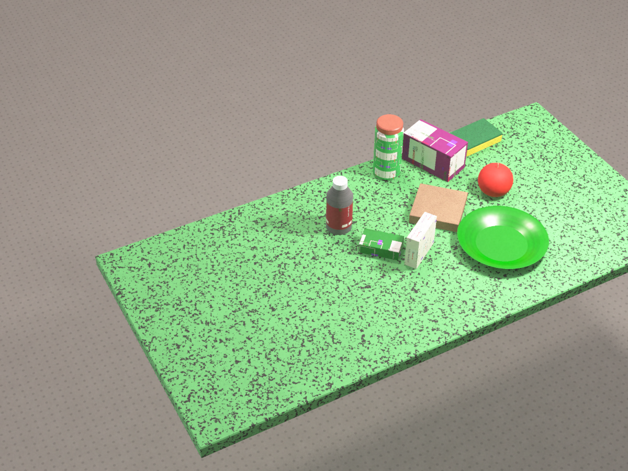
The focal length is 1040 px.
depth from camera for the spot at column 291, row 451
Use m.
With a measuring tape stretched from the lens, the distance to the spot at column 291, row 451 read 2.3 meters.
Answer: 2.3 meters
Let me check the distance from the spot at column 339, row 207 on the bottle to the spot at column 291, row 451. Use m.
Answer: 0.7 meters
